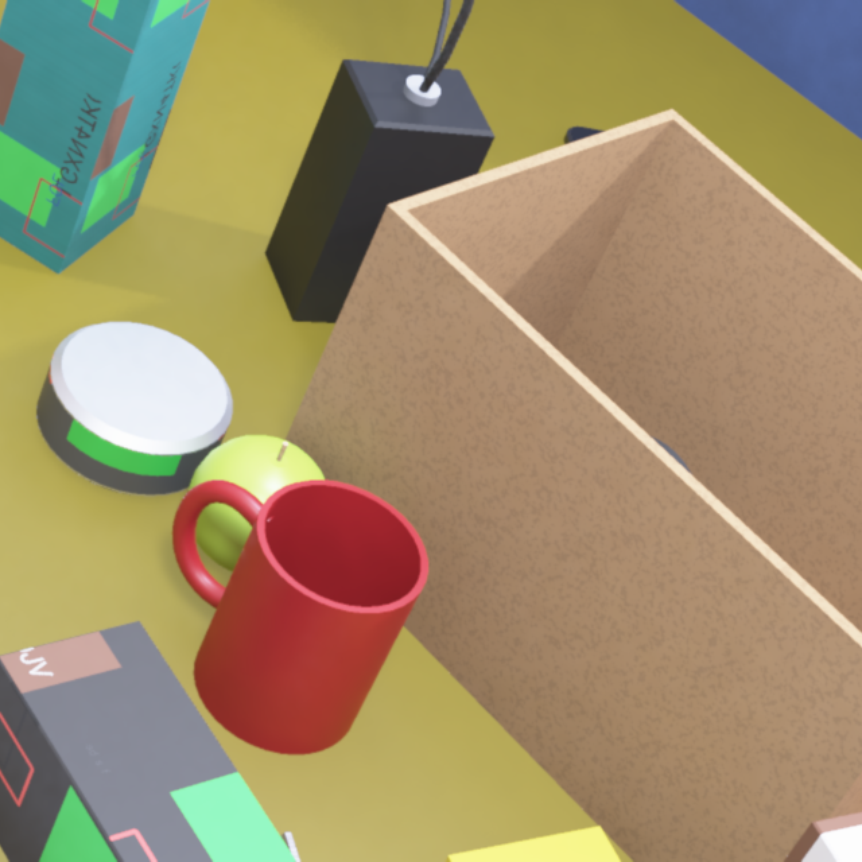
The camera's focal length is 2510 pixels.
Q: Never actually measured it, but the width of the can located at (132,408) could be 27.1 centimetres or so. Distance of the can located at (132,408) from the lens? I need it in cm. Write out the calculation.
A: Physical size ≈ 8.3 cm
Edges: (46, 378), (222, 440)
Size in the image = sqrt((222 - 46)^2 + (440 - 378)^2) = 187 px
Distance = focal length * physical size / size in the image = 2510 * 8.3 / 187 = 111.4 cm
